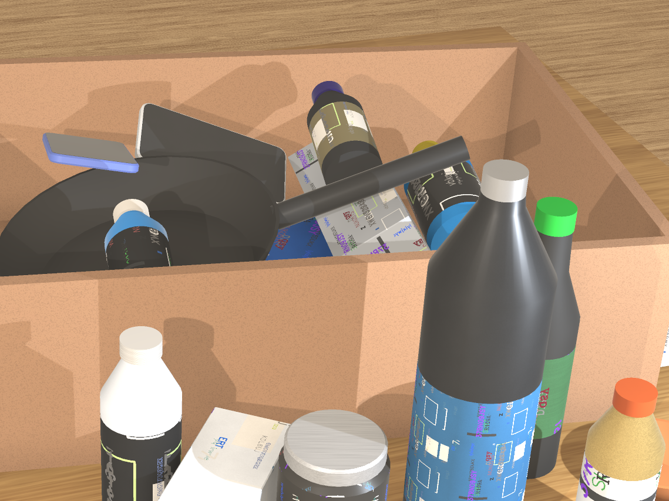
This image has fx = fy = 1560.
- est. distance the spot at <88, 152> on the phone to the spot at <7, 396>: 259 mm
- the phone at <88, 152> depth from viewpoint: 1338 mm
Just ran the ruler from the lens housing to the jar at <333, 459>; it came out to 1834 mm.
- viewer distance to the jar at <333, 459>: 1834 mm
